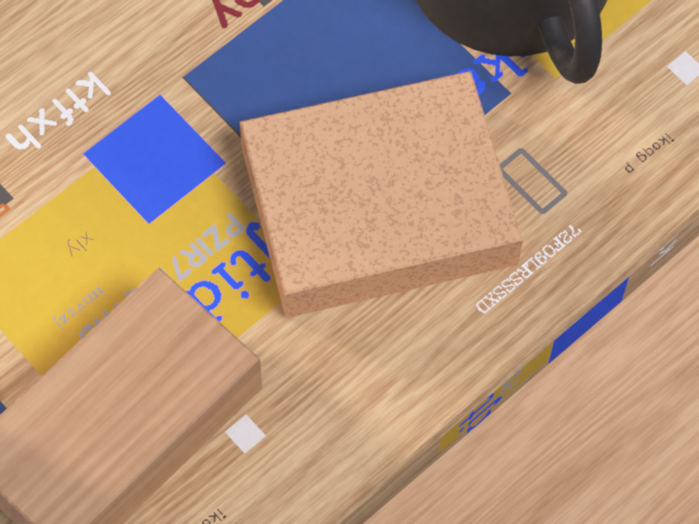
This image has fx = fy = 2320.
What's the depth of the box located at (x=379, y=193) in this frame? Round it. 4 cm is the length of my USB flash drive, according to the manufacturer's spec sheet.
86 cm
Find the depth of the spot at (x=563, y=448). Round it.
178 cm
